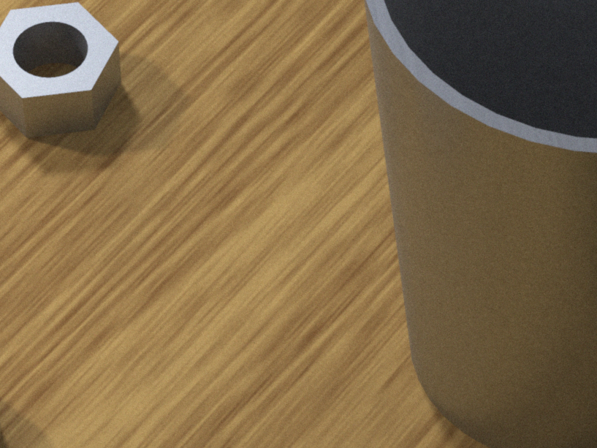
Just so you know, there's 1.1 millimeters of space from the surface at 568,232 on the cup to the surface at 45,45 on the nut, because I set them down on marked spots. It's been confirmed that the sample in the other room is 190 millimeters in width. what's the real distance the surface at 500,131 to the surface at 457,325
Straight line: 72 millimeters.
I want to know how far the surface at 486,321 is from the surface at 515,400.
~27 millimeters
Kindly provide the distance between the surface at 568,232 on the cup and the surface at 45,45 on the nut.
Roughly 173 millimeters. The 1.1 millimeters figure must have the wrong number or unit.
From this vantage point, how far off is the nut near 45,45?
Its depth is about 595 millimeters.
